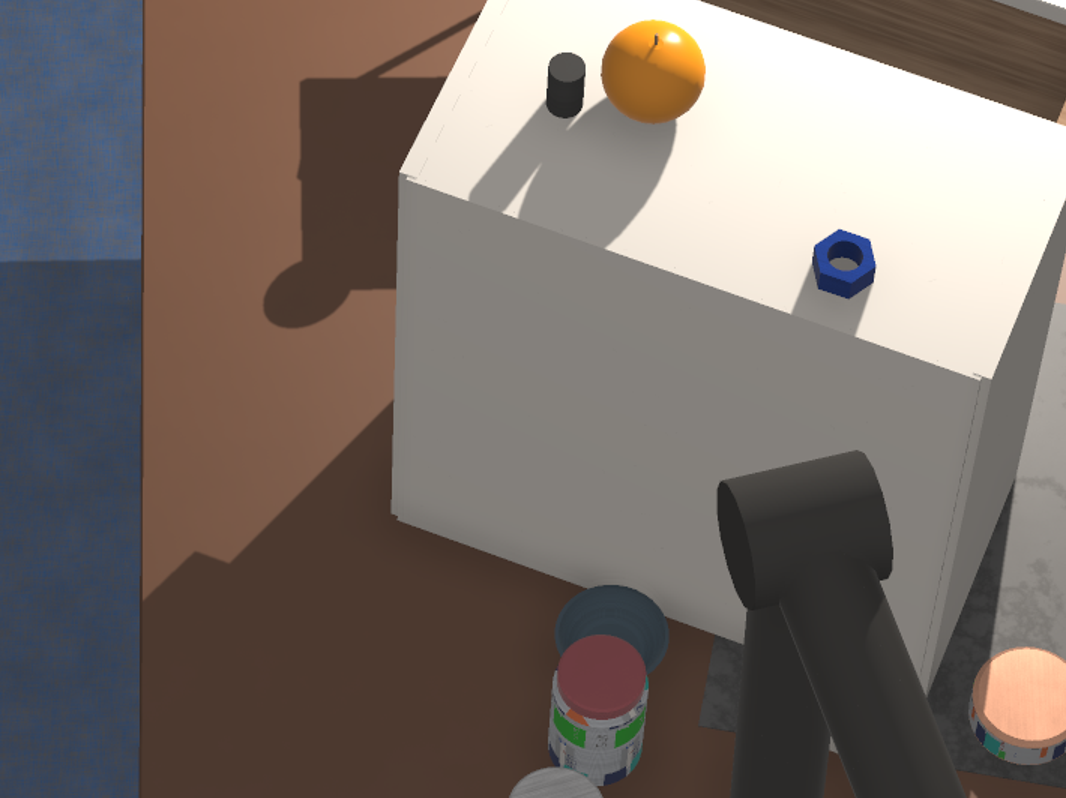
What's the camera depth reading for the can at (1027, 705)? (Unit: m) 3.63
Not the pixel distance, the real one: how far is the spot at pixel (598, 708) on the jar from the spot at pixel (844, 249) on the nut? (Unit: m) 0.42
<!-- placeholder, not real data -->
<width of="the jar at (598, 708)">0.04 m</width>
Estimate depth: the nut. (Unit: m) 3.33
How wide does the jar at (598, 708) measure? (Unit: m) 0.07
